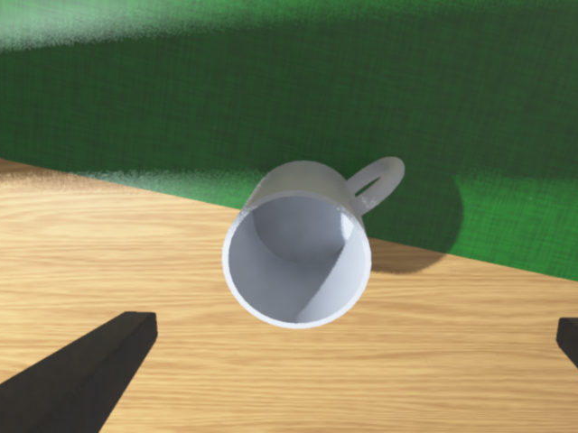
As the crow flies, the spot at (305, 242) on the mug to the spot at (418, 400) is 16.6cm.
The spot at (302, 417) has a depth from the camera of 36.9cm.
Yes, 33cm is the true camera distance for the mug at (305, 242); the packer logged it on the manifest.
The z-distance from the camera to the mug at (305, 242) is 33cm.
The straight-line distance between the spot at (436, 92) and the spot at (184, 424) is 34cm.
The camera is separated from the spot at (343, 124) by 30.7cm.
